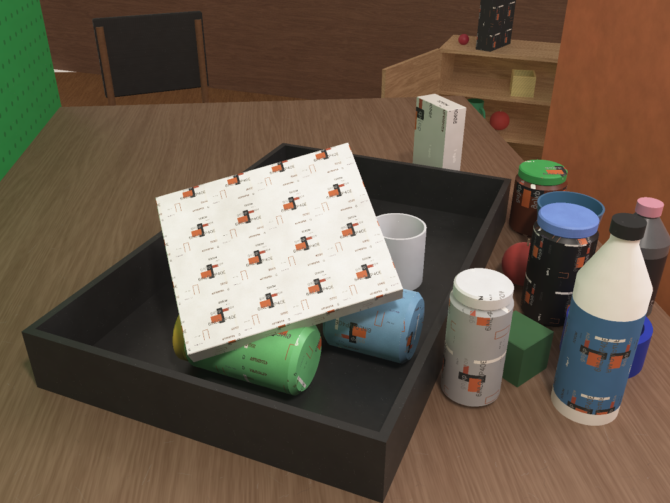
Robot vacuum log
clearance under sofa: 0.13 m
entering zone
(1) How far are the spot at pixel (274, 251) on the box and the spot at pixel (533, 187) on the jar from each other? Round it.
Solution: approx. 0.46 m
